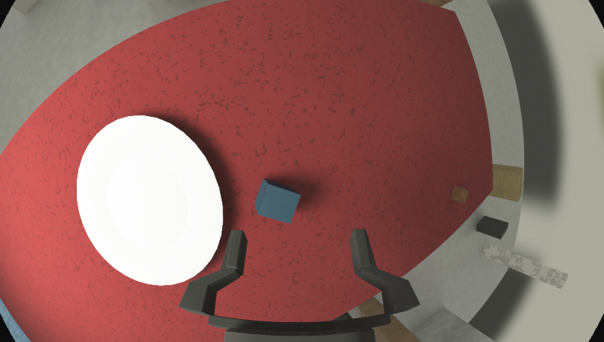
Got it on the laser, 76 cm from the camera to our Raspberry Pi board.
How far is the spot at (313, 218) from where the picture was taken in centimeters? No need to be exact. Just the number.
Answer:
29
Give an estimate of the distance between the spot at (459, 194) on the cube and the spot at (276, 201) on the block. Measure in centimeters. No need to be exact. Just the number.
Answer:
41
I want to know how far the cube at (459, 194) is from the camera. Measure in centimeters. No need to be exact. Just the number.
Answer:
37
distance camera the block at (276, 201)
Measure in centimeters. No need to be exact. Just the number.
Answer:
23
